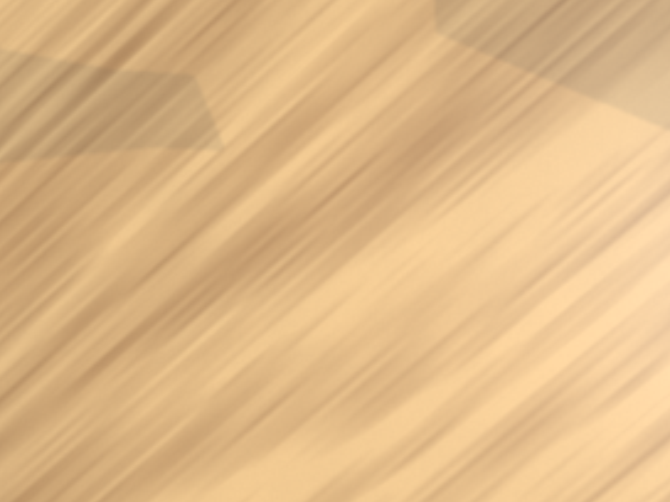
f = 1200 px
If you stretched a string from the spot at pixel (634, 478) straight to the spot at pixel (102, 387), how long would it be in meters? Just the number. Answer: 0.11
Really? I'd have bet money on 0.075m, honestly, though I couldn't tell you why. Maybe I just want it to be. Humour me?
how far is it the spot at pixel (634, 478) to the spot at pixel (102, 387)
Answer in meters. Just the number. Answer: 0.11
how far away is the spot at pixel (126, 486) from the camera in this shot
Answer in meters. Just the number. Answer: 0.251
